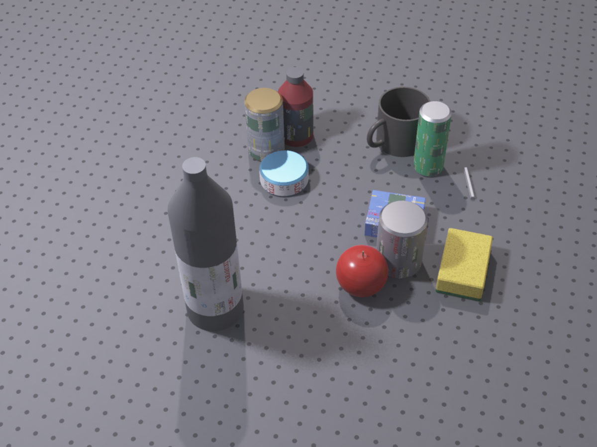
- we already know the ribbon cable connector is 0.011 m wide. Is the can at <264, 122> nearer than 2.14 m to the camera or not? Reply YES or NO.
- YES
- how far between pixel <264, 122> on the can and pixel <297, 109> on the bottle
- Roughly 0.07 m
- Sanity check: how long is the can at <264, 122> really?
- Roughly 0.12 m
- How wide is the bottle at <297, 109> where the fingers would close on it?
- Roughly 0.05 m
